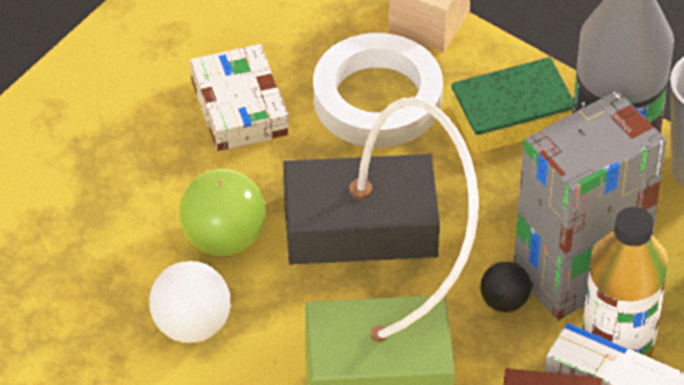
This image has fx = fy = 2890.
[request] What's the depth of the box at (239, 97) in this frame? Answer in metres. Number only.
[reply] 2.52
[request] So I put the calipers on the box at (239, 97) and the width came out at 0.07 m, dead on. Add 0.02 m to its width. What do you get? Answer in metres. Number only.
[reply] 0.09
